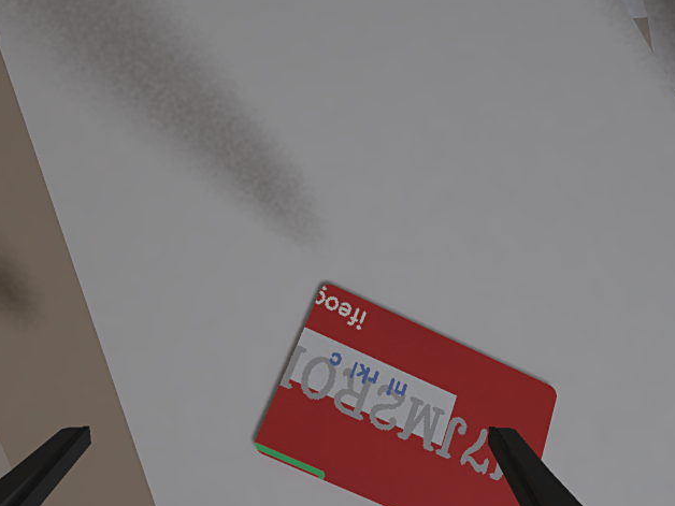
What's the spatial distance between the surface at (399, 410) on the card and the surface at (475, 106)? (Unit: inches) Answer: approx. 4.5in
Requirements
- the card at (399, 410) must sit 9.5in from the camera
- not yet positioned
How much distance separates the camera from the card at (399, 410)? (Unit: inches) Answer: approx. 6.2in
